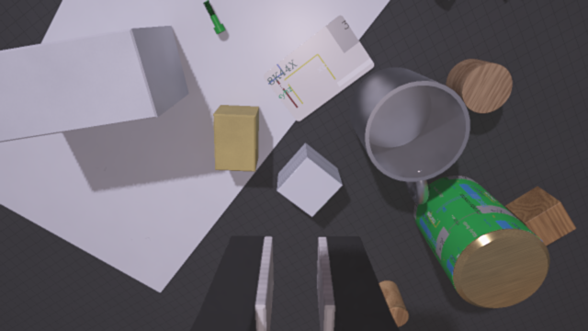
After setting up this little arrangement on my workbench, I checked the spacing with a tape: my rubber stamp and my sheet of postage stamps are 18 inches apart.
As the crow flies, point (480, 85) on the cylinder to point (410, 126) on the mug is 2.7 inches.
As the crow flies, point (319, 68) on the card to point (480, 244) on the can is 7.7 inches.
